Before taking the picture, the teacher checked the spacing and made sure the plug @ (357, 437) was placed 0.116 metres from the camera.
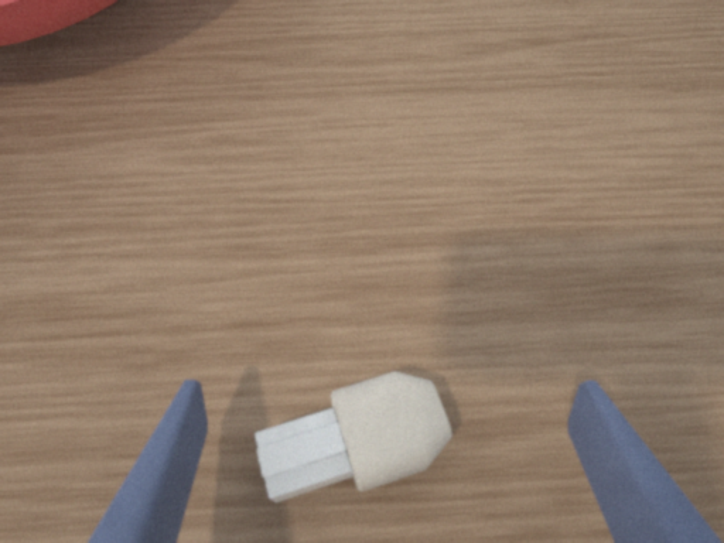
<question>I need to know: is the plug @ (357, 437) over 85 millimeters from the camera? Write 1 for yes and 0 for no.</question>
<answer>1</answer>
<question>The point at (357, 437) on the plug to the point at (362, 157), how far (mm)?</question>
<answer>89 millimeters</answer>
